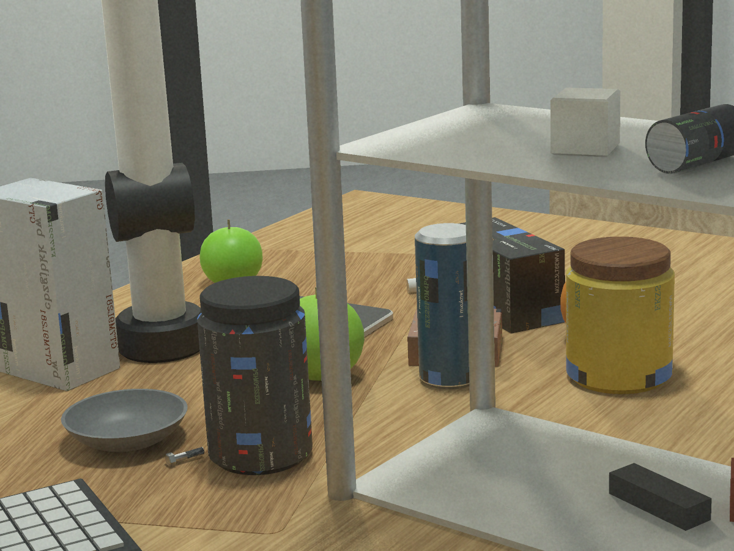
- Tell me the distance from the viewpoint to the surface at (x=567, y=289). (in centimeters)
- About 124.8 centimetres
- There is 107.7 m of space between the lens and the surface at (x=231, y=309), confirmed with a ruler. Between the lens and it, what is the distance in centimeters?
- It looks closer to 107.7 centimetres, so I'd double-check that 107.7 m.
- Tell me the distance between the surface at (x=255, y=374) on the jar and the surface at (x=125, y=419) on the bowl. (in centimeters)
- About 18 centimetres
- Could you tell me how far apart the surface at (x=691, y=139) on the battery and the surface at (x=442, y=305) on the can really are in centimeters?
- About 38.7 centimetres
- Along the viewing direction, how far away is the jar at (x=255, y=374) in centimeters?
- About 108.7 centimetres
